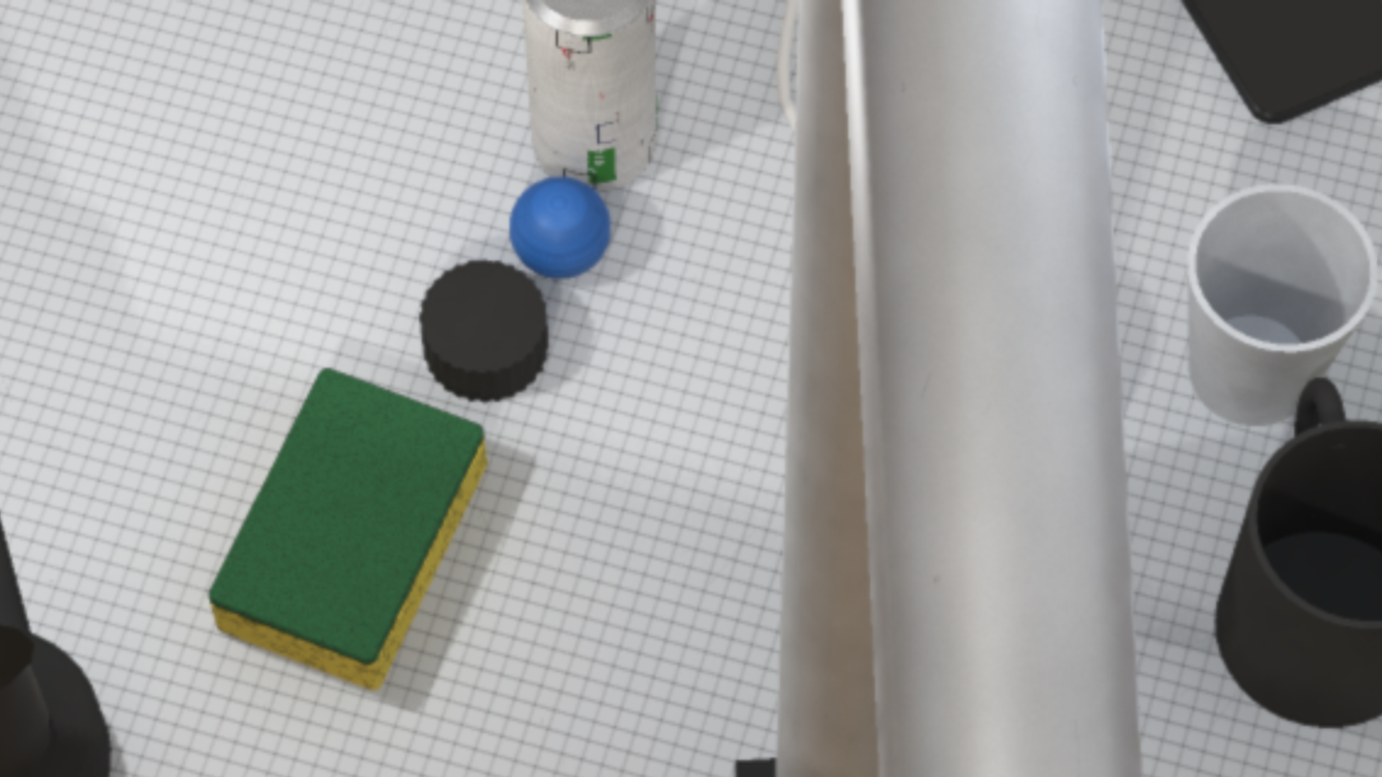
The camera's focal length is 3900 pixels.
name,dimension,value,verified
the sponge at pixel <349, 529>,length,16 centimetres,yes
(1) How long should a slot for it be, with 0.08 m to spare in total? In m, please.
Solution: 0.24
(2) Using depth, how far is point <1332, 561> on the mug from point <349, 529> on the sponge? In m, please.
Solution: 0.54
